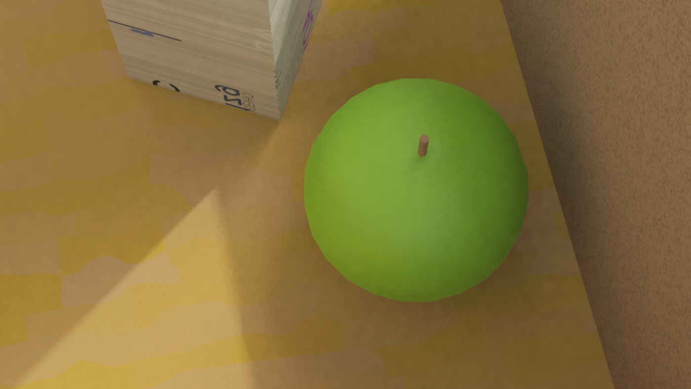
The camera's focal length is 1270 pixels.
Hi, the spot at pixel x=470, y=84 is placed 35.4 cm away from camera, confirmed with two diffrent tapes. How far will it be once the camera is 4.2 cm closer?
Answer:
31.2 cm
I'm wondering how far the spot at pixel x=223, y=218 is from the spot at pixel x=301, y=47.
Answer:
about 5.2 cm
